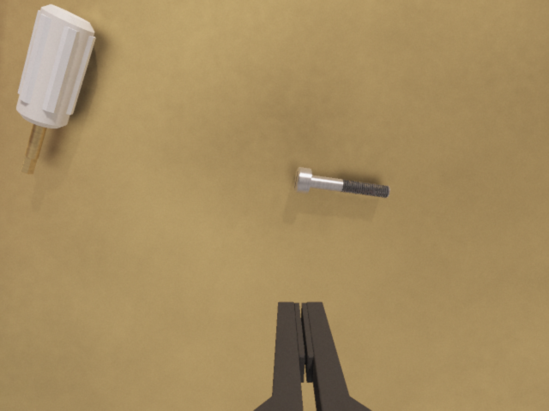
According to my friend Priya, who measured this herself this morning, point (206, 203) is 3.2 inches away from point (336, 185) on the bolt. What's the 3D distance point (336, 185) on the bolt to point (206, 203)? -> 3.2 inches
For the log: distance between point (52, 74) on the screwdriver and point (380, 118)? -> 6.8 inches
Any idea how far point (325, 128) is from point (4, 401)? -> 12.5 inches
